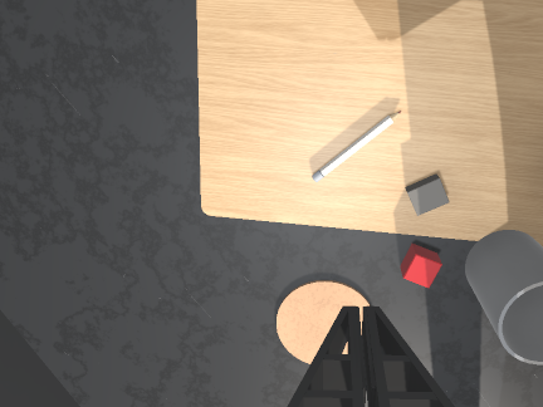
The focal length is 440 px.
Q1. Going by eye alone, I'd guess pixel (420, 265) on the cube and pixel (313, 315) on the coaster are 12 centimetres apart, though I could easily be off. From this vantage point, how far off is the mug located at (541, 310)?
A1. 36.2 centimetres

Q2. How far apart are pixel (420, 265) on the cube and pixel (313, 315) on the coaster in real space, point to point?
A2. 12.6 centimetres

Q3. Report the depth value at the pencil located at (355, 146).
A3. 38.2 centimetres

